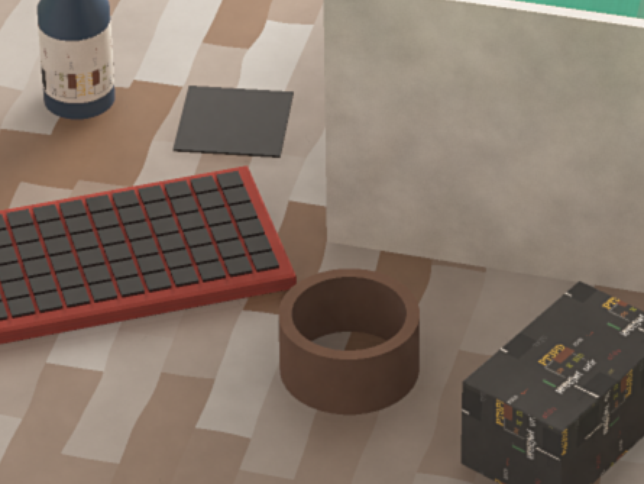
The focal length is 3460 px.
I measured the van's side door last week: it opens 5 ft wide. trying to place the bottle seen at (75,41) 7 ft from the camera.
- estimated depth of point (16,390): 8 ft
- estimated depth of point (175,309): 8 ft
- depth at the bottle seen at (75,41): 8 ft
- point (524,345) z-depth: 7 ft
